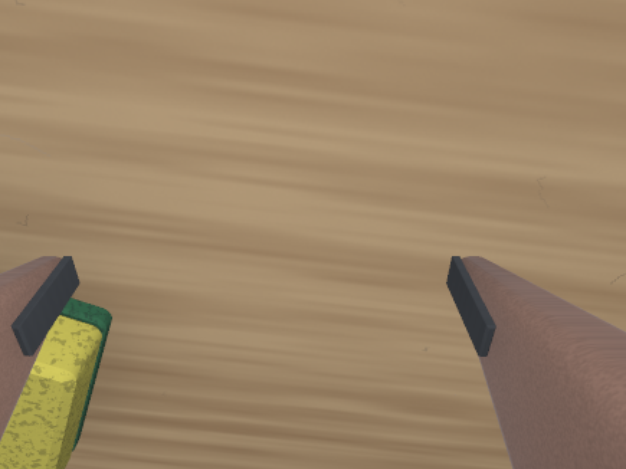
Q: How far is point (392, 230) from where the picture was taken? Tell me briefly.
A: Estimated at 113 millimeters.
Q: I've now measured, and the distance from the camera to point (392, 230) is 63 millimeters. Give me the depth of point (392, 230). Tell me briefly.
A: 63 millimeters.
